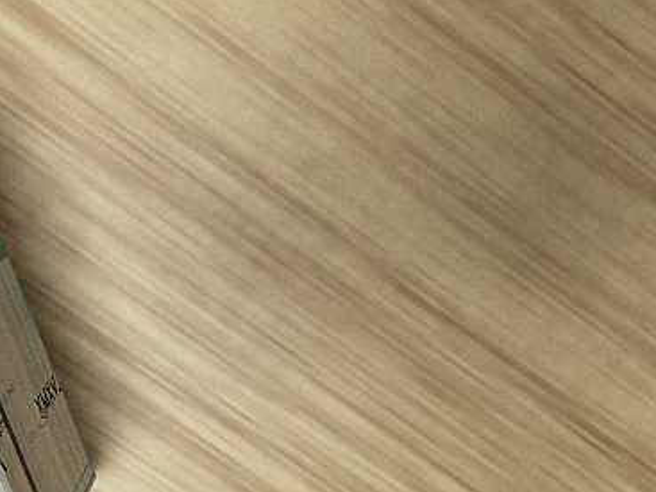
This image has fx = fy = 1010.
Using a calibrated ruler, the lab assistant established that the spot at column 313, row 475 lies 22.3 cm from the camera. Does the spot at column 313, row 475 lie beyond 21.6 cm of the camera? yes
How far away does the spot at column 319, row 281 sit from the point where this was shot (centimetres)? roughly 21.4 cm
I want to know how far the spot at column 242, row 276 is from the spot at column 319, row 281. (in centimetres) roughly 1.6 cm
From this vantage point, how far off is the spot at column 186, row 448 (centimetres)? roughly 22.1 cm
